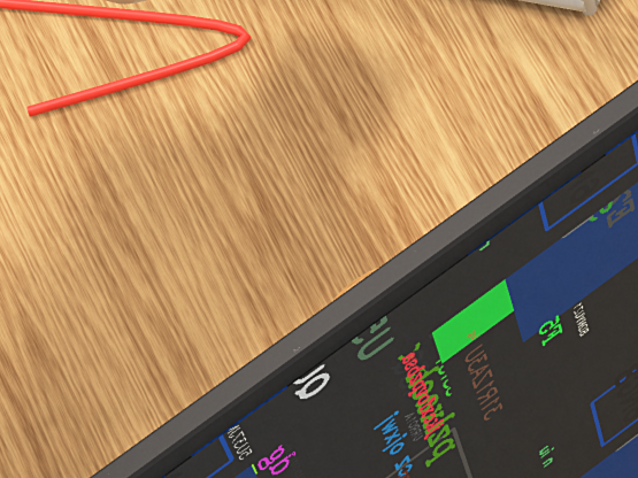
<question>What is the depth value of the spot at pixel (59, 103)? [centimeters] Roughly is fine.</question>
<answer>147 centimeters</answer>
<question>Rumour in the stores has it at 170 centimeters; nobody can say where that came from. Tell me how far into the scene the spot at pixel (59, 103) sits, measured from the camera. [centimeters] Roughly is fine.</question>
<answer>147 centimeters</answer>
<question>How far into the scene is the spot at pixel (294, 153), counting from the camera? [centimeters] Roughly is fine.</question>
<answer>144 centimeters</answer>
